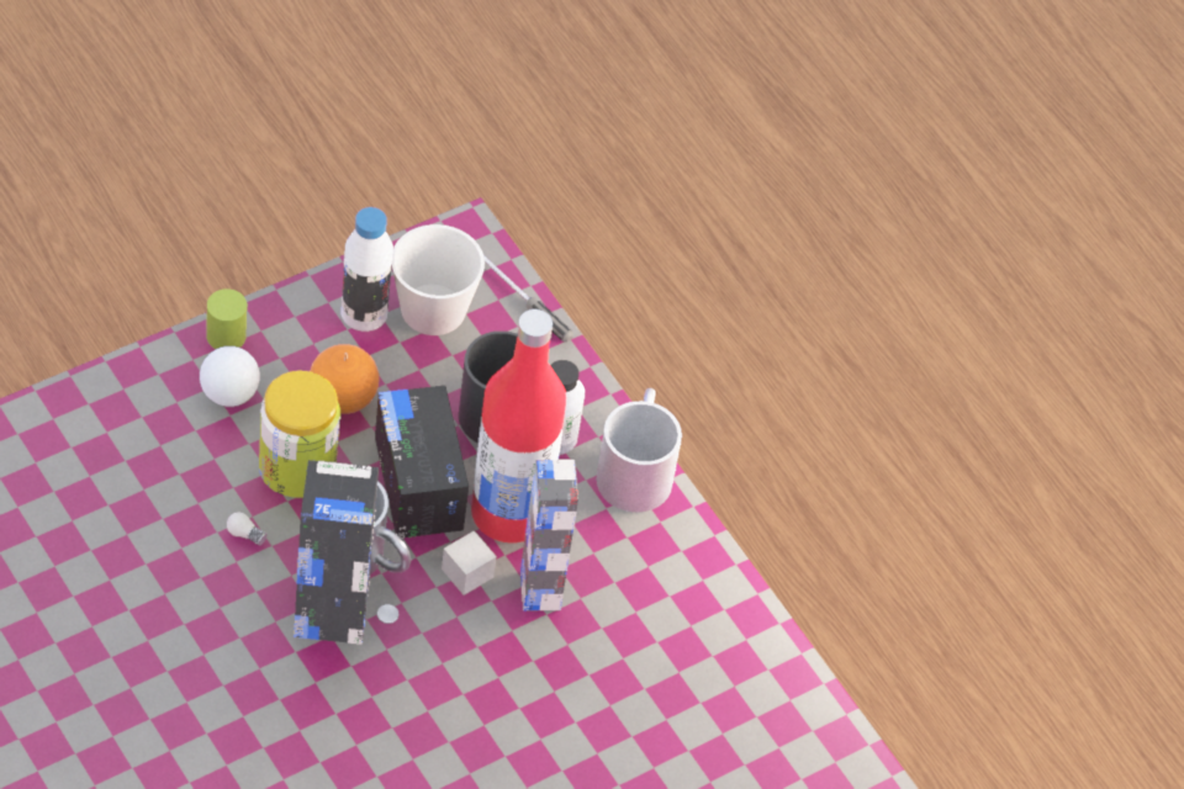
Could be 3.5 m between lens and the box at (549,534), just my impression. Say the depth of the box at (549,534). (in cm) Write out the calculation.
Actual size ≈ 4.3 cm
Opposite edges: (525, 531), (572, 538)
Size in the image = √((572 − 525)² + (538 − 531)²) = 48 px
Focal length ≈ 3780 px
Depth = focal length × actual size / size in the image = 3780 × 4.3 / 48 = 338.6 cm
